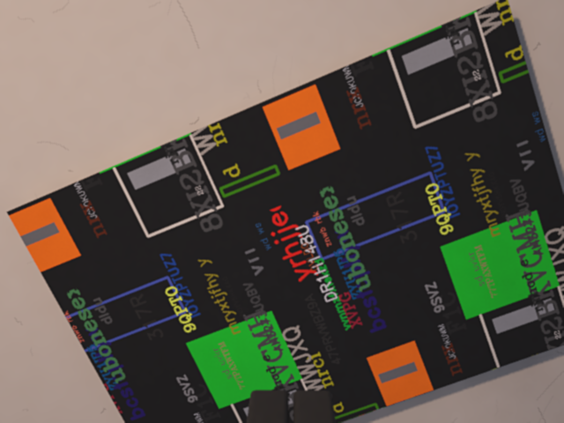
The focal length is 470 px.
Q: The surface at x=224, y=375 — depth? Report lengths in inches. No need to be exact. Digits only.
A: 9
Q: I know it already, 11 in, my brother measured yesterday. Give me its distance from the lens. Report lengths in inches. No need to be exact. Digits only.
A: 11
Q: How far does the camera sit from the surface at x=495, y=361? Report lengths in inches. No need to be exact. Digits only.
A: 11
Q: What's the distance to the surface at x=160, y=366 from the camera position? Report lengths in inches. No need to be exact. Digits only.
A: 11
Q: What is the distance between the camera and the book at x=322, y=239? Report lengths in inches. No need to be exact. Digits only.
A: 10
